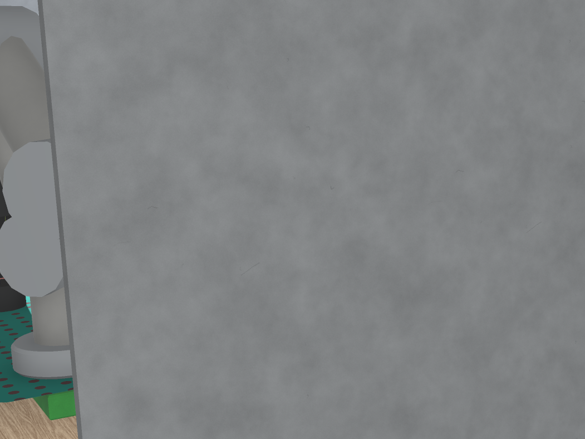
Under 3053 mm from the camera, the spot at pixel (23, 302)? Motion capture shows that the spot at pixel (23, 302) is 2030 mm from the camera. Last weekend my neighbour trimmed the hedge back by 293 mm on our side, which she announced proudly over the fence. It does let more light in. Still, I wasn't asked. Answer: Yes.
